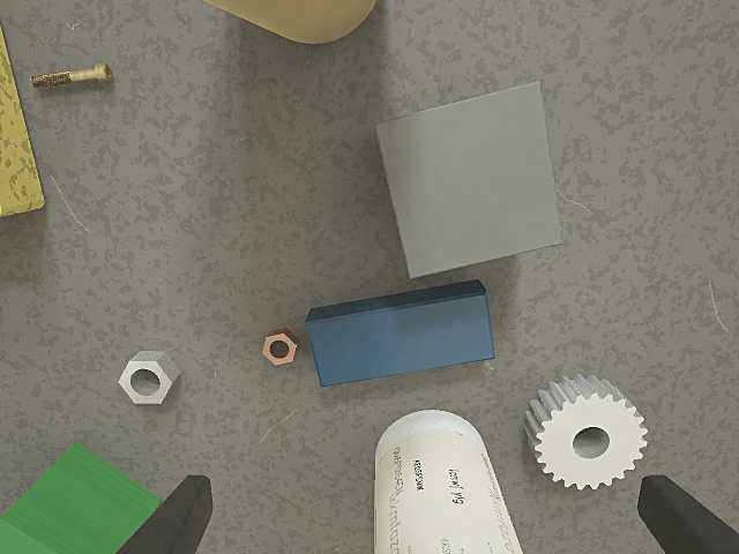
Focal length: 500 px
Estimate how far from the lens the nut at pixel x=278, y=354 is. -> ~207 mm
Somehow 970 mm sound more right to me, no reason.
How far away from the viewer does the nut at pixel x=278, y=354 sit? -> ~207 mm
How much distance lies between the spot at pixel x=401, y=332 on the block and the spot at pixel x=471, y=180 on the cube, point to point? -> ~69 mm
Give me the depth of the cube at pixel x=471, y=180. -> ~144 mm
